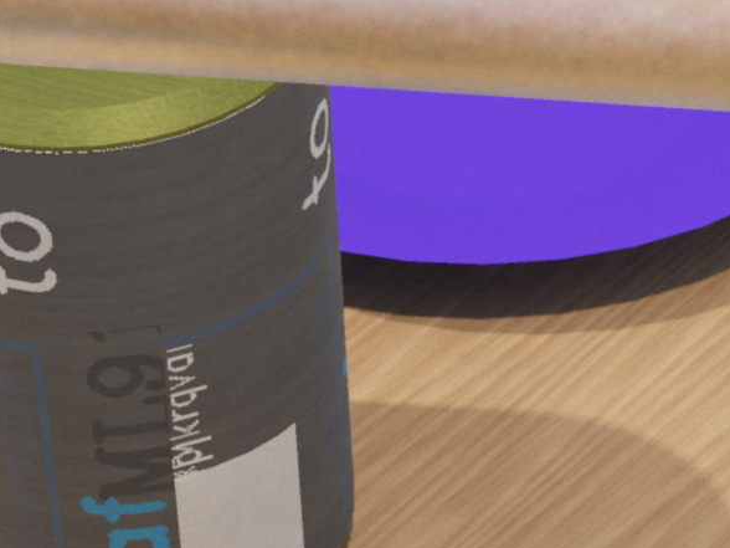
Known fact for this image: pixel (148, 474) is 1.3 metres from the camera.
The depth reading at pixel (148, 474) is 1.3 metres.
